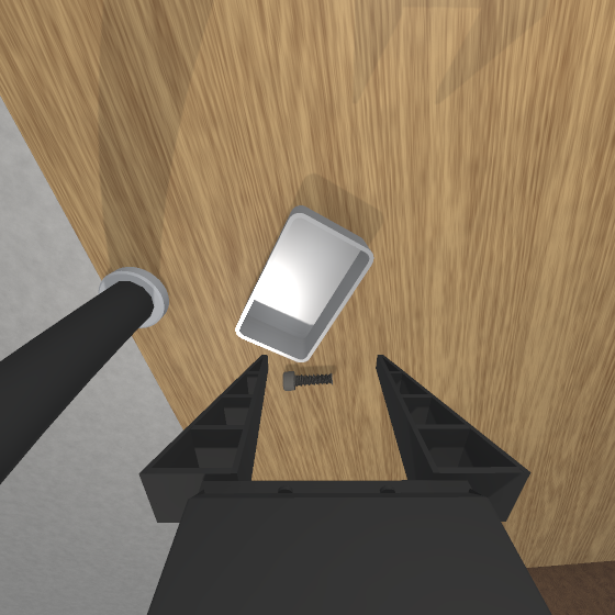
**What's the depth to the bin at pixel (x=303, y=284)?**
The depth is 41.9 centimetres.

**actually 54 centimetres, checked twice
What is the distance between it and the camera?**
The camera is 54 centimetres from the bin at pixel (x=303, y=284).

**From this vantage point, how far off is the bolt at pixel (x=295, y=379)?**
That's 61.5 centimetres.

